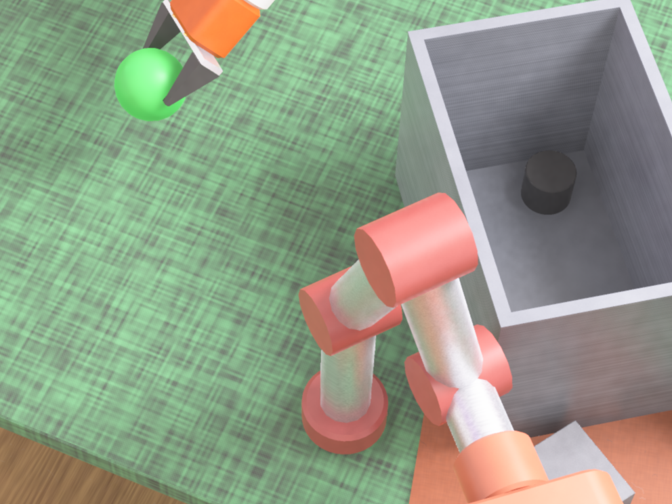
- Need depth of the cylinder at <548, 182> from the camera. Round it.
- Roughly 5 ft
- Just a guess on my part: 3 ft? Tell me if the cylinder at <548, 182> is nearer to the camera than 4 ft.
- Nope
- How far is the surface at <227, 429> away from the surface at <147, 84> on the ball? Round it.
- Roughly 1 ft
